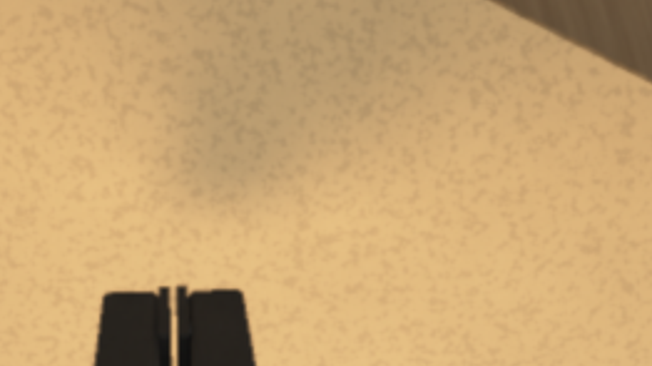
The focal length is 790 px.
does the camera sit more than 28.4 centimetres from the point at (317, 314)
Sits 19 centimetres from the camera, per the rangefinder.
no
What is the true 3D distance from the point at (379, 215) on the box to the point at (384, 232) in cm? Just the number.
0.5
